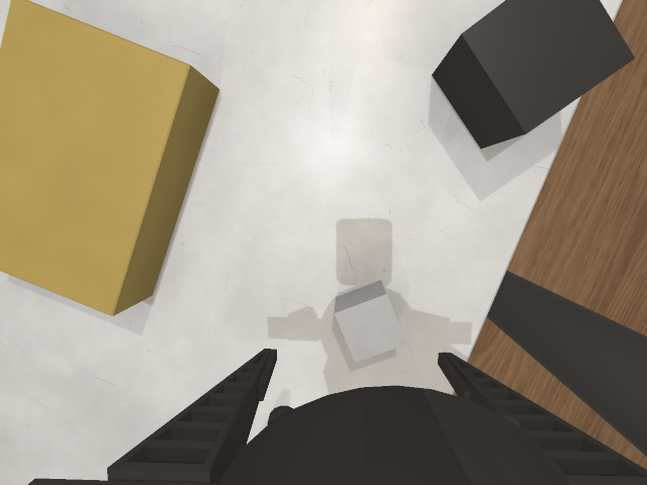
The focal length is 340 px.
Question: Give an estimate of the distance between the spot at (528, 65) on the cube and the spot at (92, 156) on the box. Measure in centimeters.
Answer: 21.7 cm

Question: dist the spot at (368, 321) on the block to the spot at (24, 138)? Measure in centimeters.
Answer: 21 cm

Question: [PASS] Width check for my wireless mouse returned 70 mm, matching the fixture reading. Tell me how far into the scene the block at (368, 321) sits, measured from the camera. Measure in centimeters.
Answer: 19.6 cm

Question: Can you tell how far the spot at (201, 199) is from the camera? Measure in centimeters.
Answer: 22.4 cm

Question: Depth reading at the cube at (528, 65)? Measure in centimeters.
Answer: 15.2 cm

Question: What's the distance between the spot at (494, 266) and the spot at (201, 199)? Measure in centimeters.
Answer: 19.3 cm

